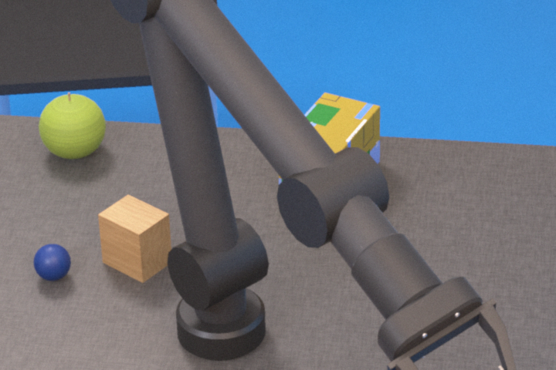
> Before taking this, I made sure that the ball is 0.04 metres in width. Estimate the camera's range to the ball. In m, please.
About 2.04 metres
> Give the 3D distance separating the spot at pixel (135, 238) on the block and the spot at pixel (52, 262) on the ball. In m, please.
About 0.1 metres
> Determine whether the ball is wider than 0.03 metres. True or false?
True
